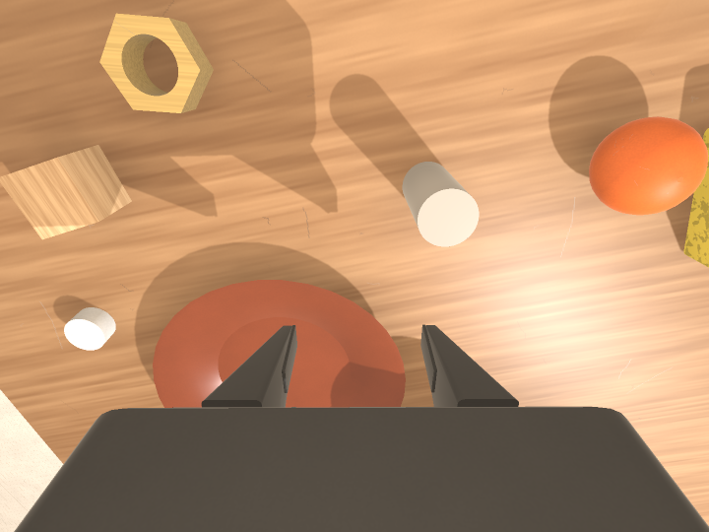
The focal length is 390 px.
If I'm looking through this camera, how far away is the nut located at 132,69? 15.2 cm.
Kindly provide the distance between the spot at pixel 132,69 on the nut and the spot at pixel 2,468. 186.7 cm.
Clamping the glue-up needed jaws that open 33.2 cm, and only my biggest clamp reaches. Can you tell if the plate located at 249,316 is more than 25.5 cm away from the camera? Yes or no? No.
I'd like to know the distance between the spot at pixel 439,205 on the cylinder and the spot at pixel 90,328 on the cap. 19.2 cm.
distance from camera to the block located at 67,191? 15.6 cm.
